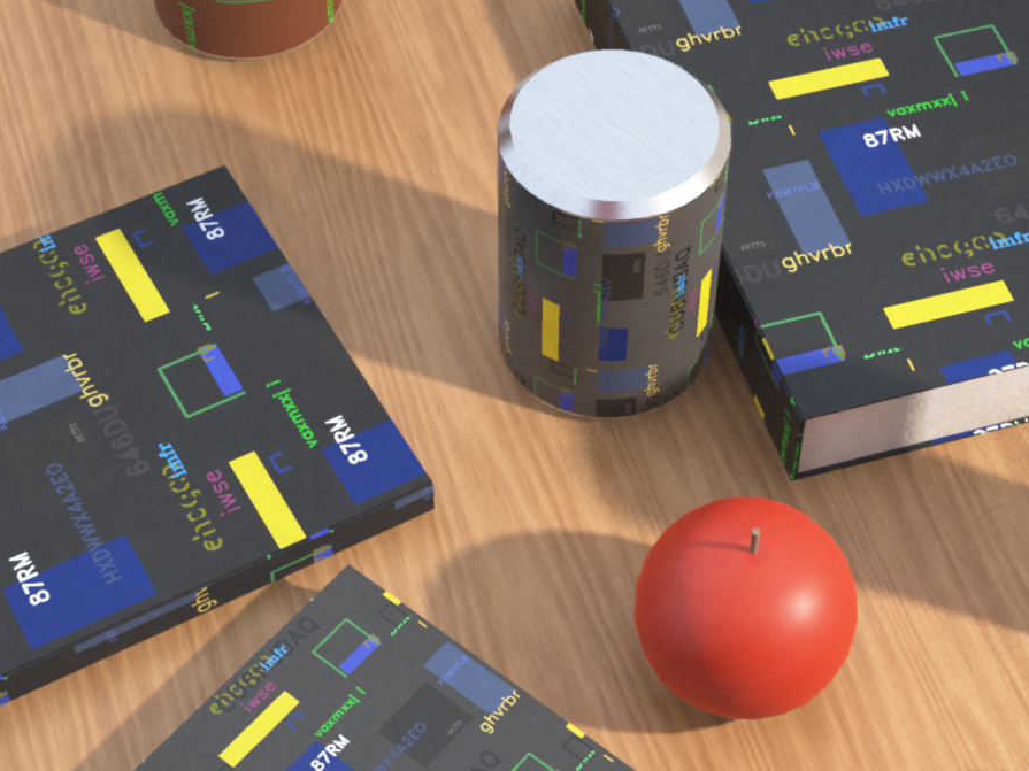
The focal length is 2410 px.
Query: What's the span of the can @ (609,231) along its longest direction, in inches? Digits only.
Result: 5
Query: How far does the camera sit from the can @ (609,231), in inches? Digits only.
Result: 29.3
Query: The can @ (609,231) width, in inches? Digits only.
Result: 2.8
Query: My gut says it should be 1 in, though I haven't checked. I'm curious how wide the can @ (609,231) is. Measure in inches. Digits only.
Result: 2.8
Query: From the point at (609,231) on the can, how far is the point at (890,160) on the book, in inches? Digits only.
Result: 6
